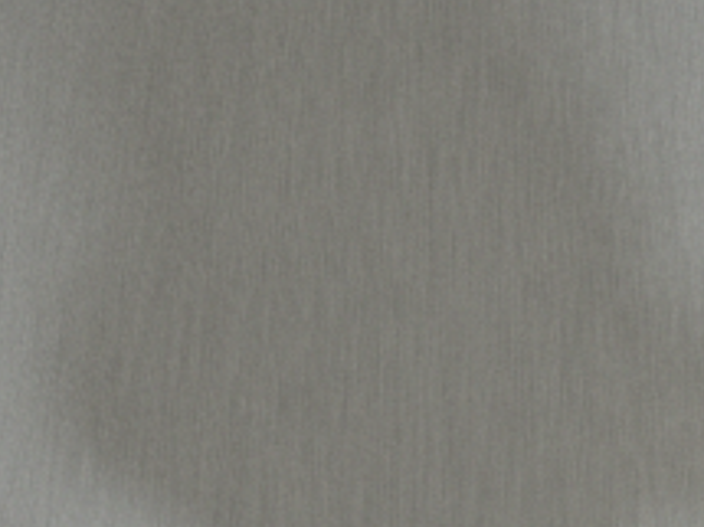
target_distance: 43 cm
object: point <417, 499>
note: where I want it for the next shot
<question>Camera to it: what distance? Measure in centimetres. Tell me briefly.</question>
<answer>Maybe 22.9 cm.</answer>
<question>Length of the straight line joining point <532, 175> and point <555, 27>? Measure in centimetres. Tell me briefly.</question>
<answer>That's roughly 3.1 cm.</answer>
